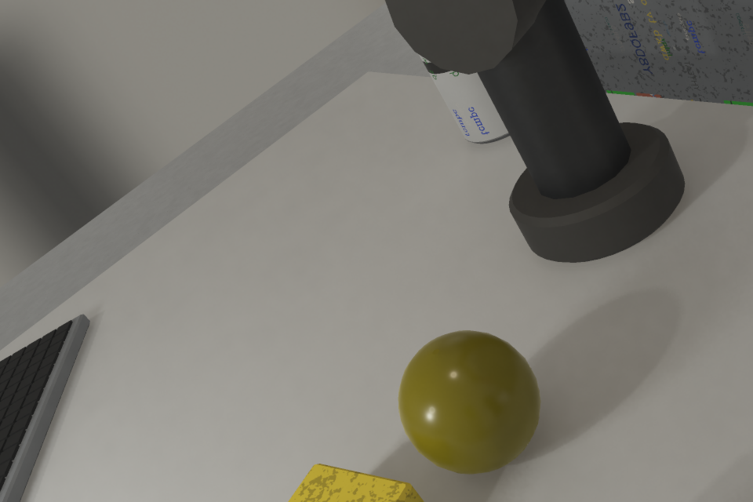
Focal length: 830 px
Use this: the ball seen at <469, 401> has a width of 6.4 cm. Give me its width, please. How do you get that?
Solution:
Real span ≈ 6.4 cm, as given
There's nothing to calculate: the width is 6.4 cm.
